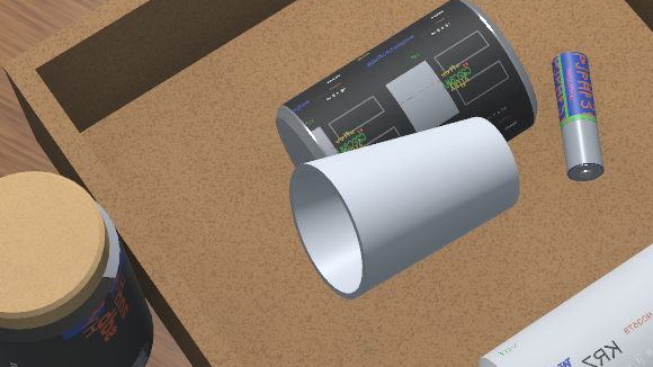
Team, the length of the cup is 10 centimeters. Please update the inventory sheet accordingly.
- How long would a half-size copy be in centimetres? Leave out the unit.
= 5
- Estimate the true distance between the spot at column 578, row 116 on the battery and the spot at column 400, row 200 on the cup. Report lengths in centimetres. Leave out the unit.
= 13.8
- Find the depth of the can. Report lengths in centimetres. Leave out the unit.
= 115.5
